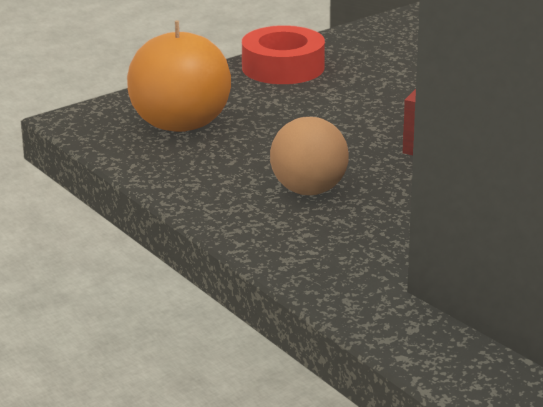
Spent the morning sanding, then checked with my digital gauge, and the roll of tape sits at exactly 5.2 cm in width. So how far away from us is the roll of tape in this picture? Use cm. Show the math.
Physical span = 5.2 cm (as stated)
Endpoints: (242, 54), (324, 54)
Span in pixels = 324 - 242 = 82 px
Focal length ≈ 1500 px
Distance from the camera = focal length * physical span / span in pixels = 1500 * 5.2 / 82 = 95.1 cm
